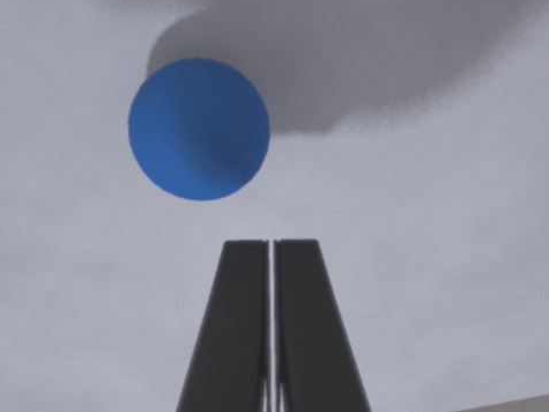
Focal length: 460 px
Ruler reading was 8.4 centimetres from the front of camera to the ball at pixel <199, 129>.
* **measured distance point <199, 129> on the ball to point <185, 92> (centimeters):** 0.7
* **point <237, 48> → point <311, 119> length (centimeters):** 2.4
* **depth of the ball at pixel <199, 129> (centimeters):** 8.4
